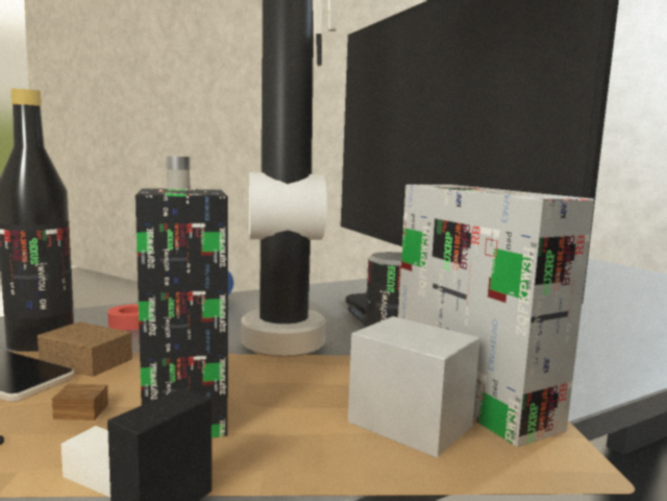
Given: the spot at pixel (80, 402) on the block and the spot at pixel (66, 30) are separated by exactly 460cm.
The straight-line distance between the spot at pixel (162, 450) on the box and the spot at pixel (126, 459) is 2cm.
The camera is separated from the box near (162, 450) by 34cm.
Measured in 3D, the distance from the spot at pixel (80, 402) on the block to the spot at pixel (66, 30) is 460cm.
